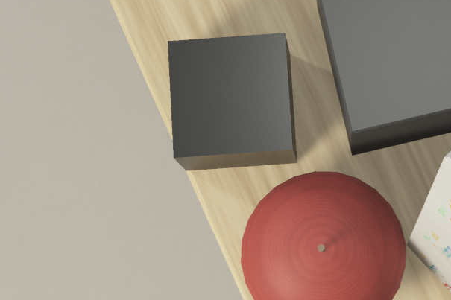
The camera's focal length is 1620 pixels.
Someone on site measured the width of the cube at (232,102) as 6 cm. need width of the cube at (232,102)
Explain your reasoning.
Actual span = 6.0 cm (your figure)
So the width is 6.0 cm.
